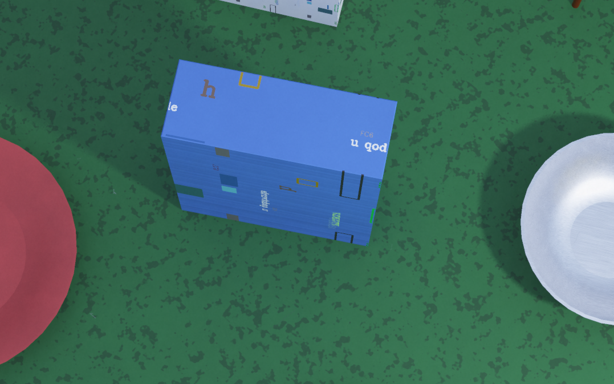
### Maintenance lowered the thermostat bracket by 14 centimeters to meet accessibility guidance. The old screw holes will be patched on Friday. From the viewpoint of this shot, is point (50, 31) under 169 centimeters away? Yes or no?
yes

